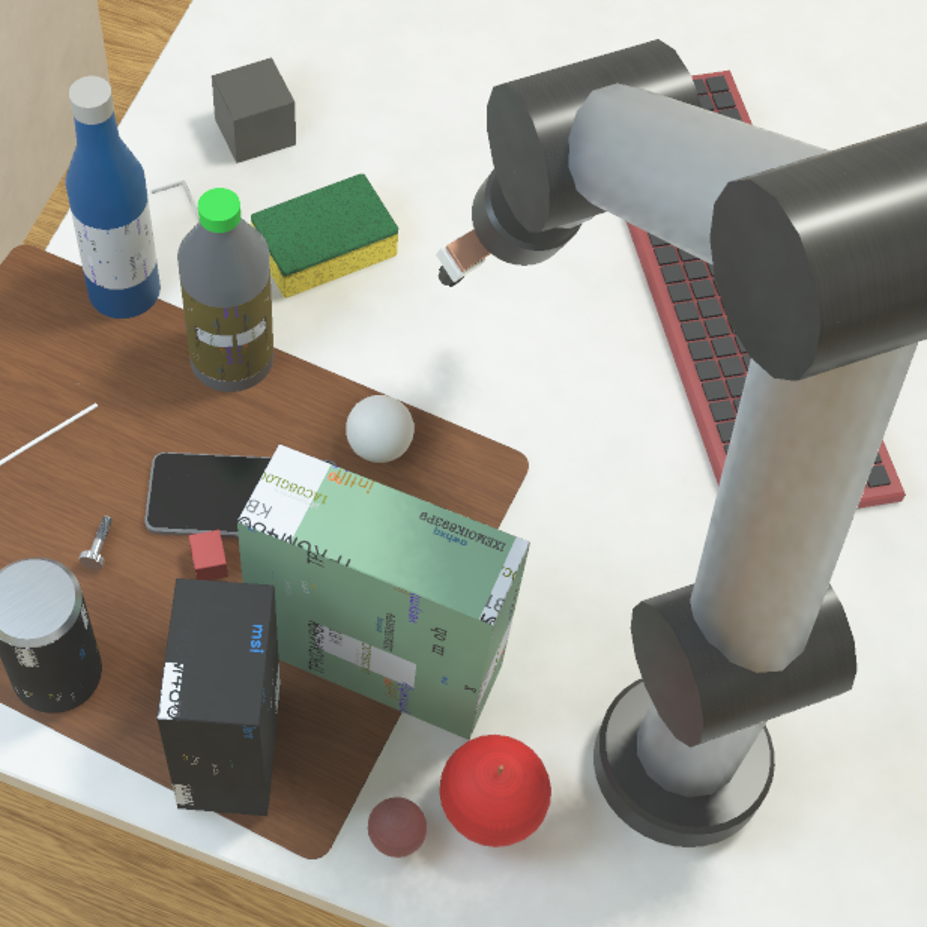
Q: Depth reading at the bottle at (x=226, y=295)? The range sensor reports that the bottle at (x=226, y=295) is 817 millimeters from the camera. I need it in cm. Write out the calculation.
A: Depth ≈ 81.7 cm (given)
So the depth is 81.7 cm.
